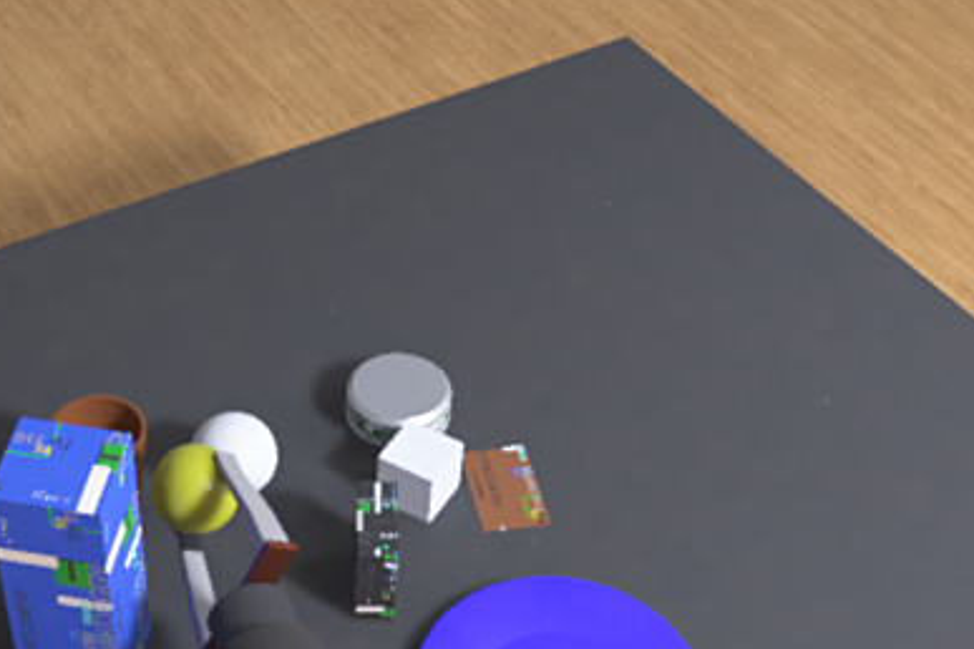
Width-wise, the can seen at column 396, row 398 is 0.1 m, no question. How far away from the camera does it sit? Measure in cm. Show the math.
Real size = 10.0 cm (given)
Endpoints: (348, 401), (449, 401)
Apparent size = 449 - 348 = 101 px
Focal length ≈ 1690 px
Depth = focal length * real size / apparent size = 1690 * 10.0 / 101 = 167.3 cm
